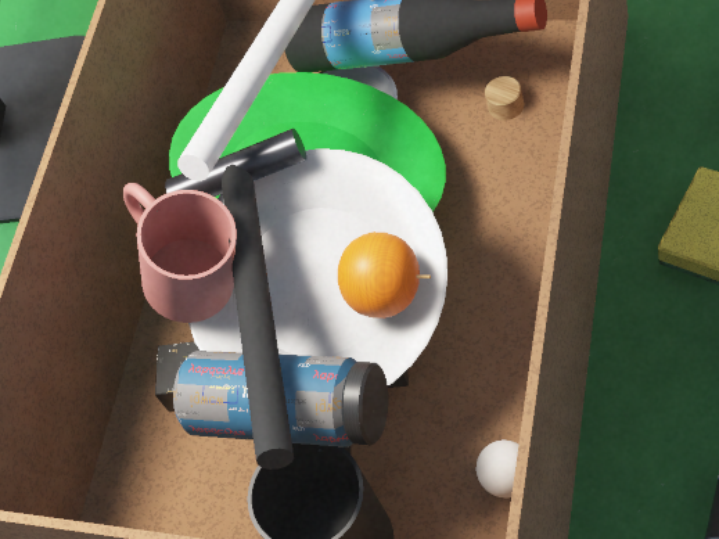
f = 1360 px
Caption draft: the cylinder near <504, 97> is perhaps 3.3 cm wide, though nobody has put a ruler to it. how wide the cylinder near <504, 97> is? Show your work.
Depth ≈ 120.0 cm
Edge pixels: (486, 102), (522, 94)
Size in pixels = sqrt((522 - 486)^2 + (102 - 94)^2) = 37 px
Actual size = depth * size in pixels / focal length = 120.0 * 37 / 1360 = 3.3 cm
